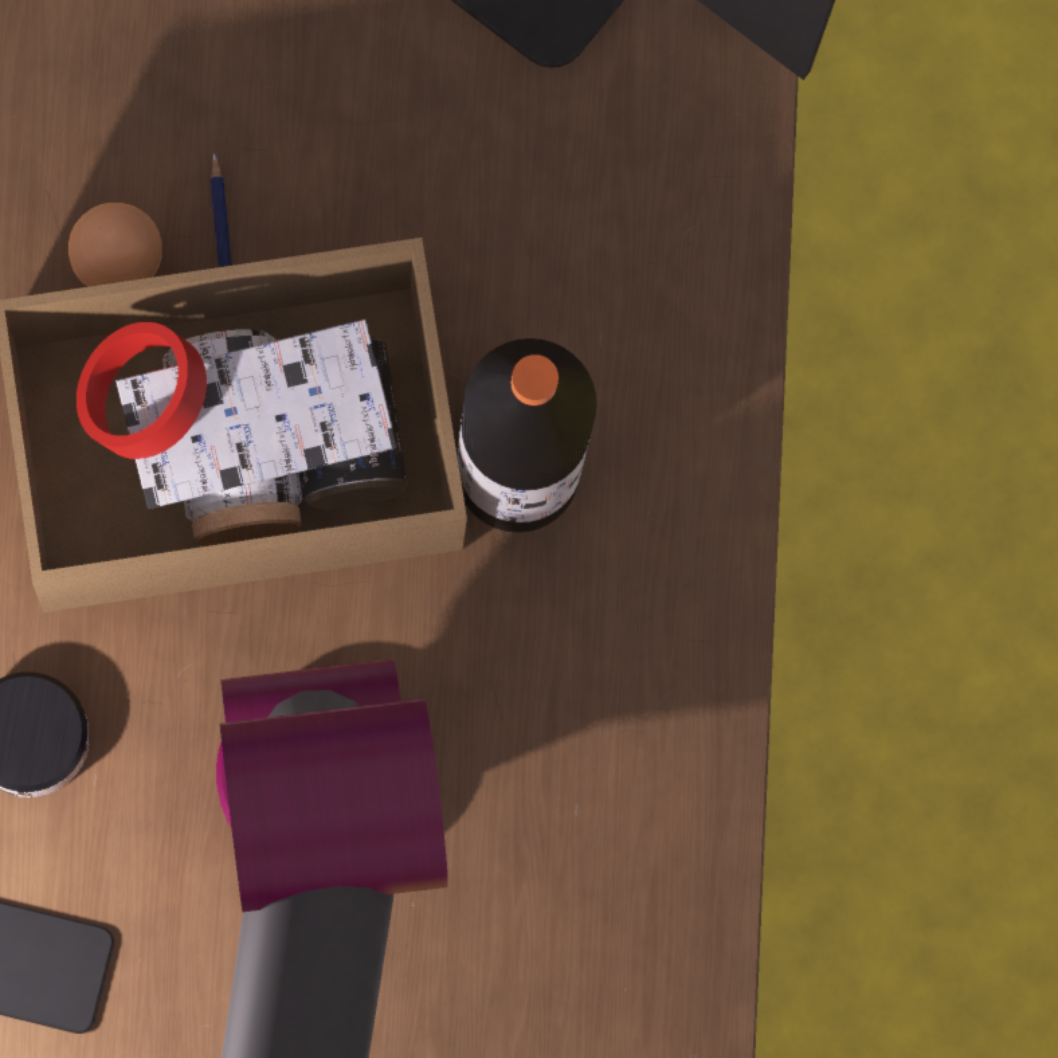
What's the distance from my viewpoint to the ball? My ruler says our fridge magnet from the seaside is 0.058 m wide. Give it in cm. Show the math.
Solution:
Real size ≈ 6.3 cm
Endpoints: (69, 249), (158, 236)
Size in the image = √((158 − 69)² + (249 − 236)²) = 90 px
Focal length ≈ 4700 px
Depth = focal length × real size / size in the image = 4700 × 6.3 / 90 = 329.0 cm
